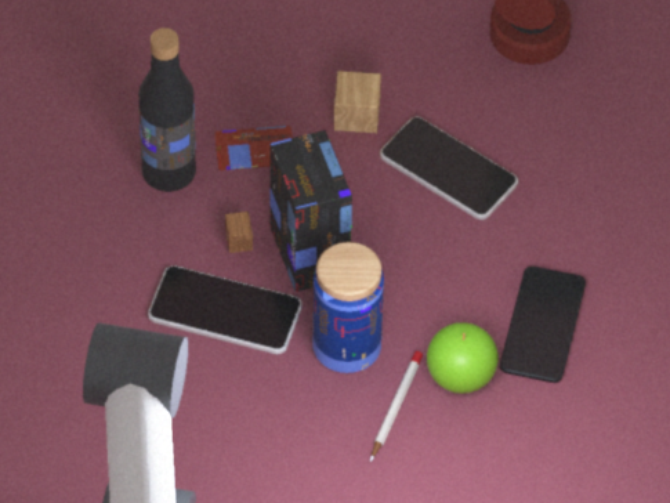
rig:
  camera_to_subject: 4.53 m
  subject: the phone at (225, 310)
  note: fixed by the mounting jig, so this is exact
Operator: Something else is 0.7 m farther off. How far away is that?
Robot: 5.23 m
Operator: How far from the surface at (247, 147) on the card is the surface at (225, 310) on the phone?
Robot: 0.23 m
